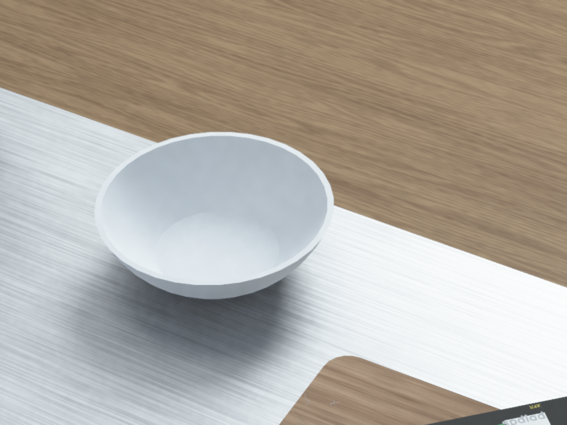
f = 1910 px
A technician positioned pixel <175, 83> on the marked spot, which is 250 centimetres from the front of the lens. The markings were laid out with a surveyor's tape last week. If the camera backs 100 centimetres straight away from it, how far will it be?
350 centimetres
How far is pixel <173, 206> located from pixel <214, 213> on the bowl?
2.3 centimetres
